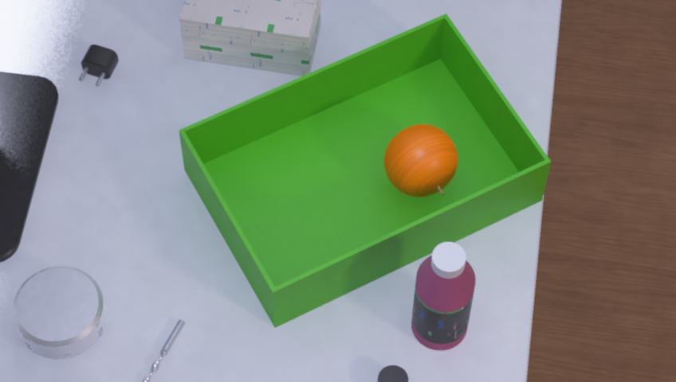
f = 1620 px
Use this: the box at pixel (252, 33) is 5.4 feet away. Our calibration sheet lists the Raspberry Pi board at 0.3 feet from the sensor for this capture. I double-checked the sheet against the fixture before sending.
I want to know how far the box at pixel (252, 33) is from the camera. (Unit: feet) 5.4
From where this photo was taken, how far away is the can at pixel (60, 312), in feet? 5
